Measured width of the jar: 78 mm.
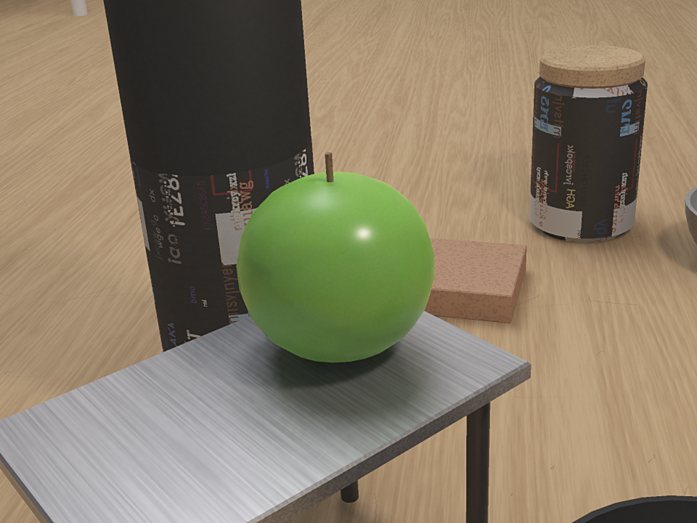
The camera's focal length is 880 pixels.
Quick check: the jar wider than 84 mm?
no
